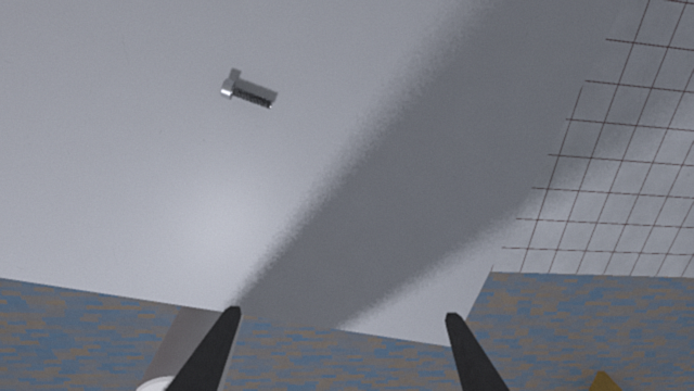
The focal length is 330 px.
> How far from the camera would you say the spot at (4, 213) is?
286 mm
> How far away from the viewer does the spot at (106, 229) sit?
300 mm
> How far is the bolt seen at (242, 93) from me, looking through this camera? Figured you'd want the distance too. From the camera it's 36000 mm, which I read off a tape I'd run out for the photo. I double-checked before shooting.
About 259 mm, going by the photo. Is 36000 mm a typo?
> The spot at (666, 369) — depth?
1750 mm
